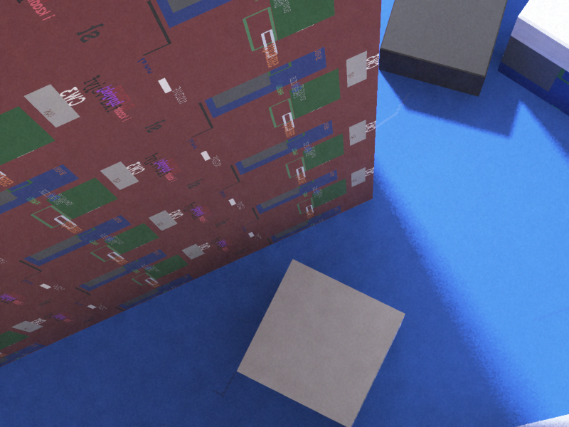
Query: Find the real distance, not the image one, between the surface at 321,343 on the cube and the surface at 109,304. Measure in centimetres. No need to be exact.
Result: Looks like 7 cm.
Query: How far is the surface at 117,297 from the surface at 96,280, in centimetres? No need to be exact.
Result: approx 4 cm
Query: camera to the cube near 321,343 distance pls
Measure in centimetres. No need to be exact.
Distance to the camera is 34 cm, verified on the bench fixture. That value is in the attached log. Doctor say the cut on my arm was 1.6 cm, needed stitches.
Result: The camera is 34 cm from the cube near 321,343.
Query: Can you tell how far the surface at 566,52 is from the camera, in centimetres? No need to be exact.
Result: The camera is 34 cm from the surface at 566,52.
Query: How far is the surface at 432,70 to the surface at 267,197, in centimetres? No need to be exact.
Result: 9 cm
